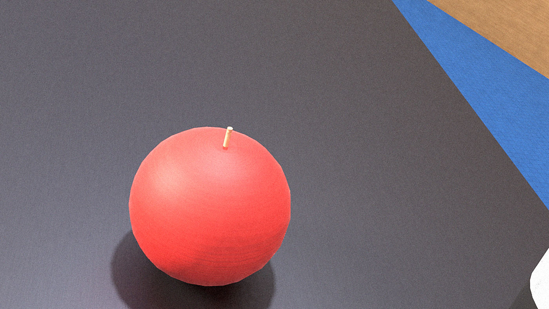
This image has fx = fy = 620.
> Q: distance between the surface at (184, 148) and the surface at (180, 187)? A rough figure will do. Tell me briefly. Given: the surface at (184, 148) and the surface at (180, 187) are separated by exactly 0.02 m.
The Euclidean distance from the surface at (184, 148) to the surface at (180, 187) measures 0.02 m.
